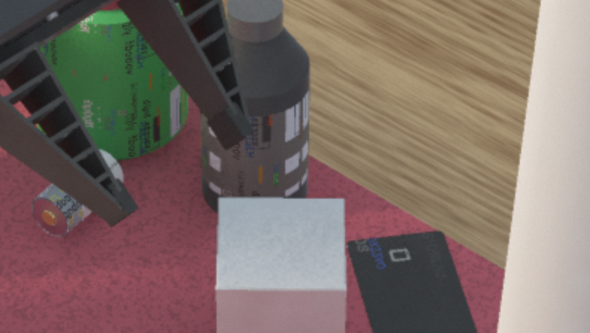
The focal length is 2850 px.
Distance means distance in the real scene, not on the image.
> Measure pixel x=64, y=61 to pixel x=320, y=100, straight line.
3.5 feet.
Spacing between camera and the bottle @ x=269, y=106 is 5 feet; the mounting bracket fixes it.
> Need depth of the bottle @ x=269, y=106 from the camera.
5 feet.
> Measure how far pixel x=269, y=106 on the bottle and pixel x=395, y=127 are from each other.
3.6 feet.
